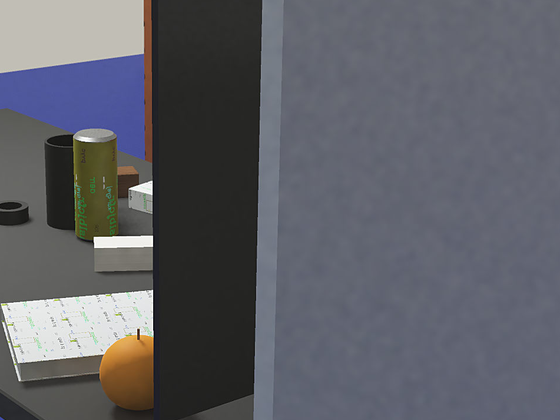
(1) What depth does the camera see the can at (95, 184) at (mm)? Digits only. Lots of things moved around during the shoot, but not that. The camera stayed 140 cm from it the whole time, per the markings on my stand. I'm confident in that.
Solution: 1400
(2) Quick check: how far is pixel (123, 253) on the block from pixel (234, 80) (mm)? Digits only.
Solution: 531
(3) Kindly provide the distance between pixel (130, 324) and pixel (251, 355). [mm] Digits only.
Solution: 278
